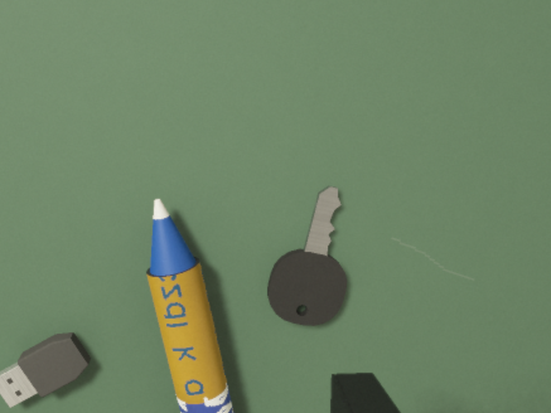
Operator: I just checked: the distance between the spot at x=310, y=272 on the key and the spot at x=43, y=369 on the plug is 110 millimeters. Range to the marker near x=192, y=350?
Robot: That's 219 millimeters.
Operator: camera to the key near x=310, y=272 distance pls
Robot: It's 236 millimeters away.
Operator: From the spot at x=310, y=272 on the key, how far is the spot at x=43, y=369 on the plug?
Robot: It comes to 110 millimeters.
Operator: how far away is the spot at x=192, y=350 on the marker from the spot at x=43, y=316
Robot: I get 62 millimeters.
